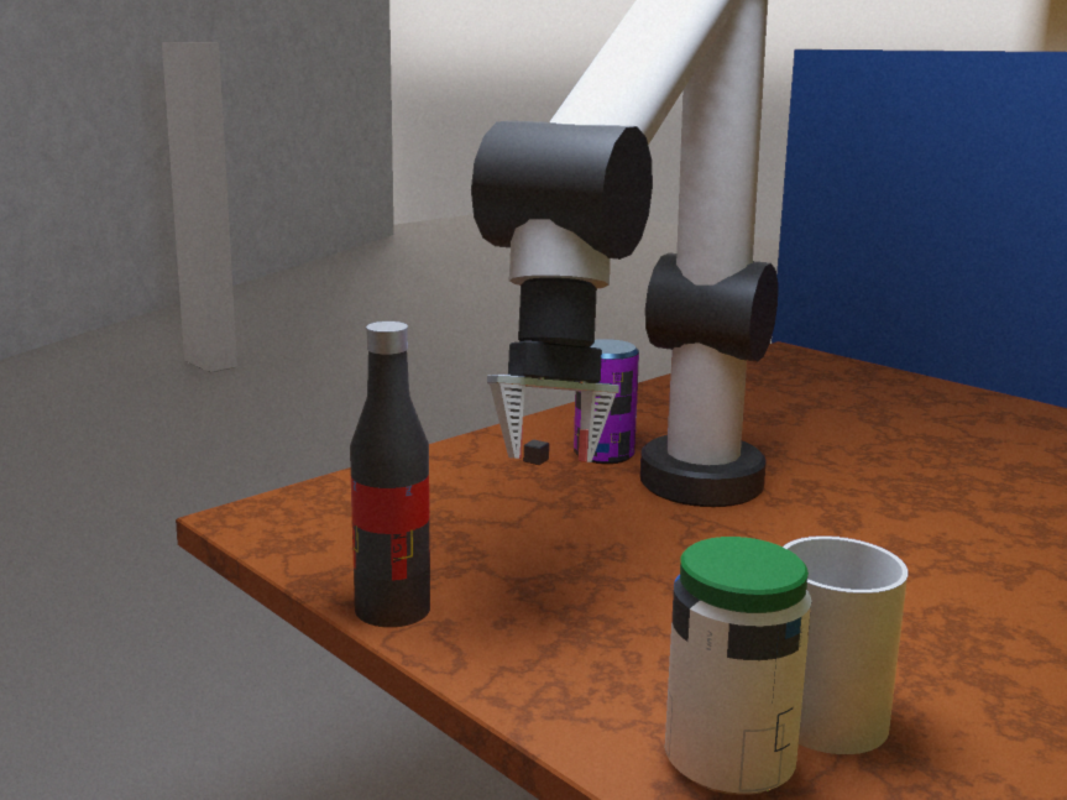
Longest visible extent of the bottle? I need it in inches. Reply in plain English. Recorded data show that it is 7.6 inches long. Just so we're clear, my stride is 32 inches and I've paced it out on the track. The answer is 7.6 inches.
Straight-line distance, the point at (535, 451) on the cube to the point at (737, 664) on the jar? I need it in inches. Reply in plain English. 17.8 inches
